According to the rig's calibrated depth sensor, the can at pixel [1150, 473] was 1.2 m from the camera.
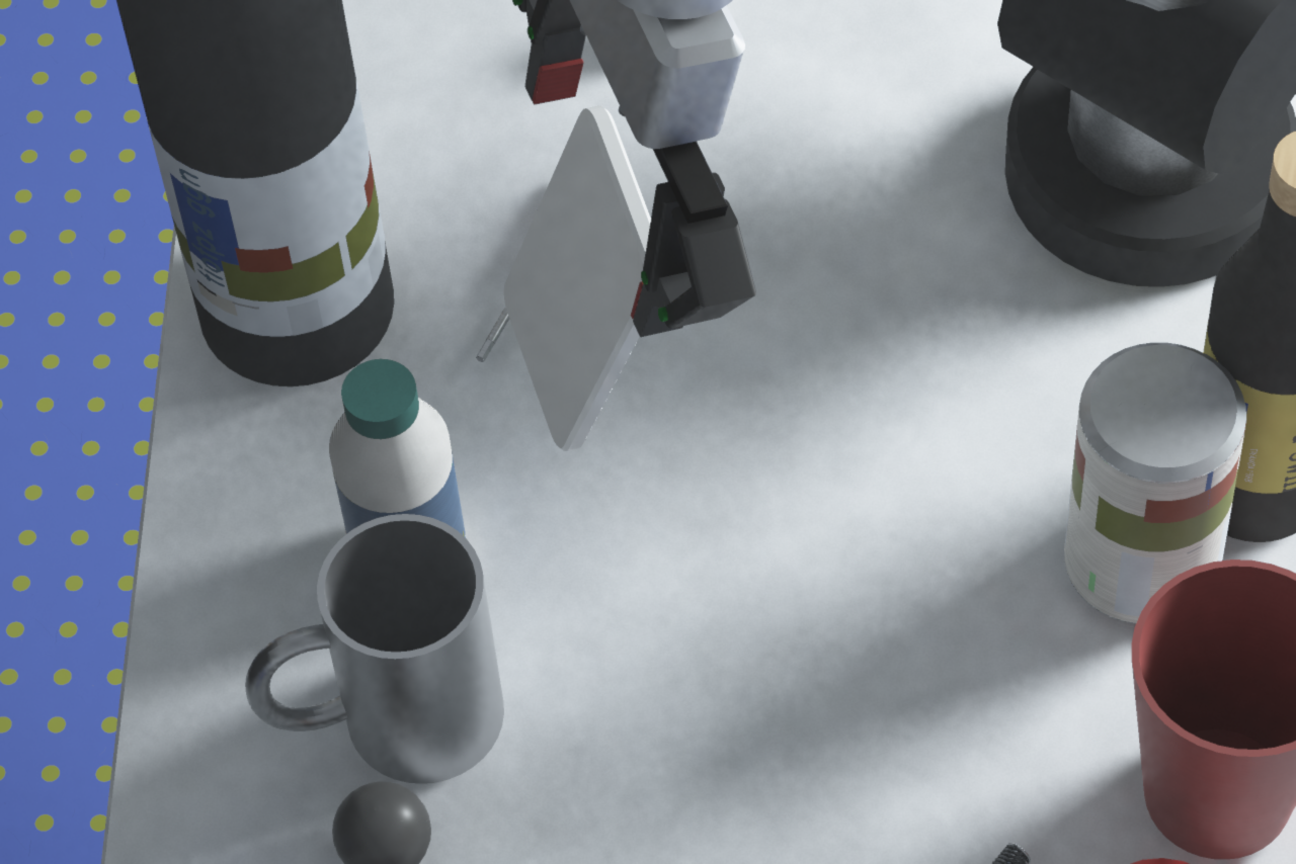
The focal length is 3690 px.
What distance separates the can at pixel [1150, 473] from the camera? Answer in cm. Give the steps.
Distance from the camera ≈ 120.0 cm (your figure)
No estimate is needed, so the answer is 120.0 cm.
